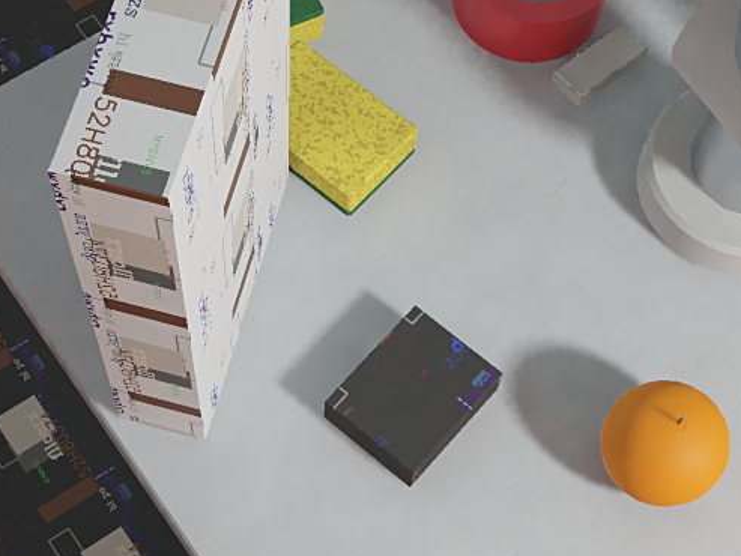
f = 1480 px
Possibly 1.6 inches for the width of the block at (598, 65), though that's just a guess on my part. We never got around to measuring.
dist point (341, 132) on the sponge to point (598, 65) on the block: 7.8 inches
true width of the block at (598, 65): 1.2 inches
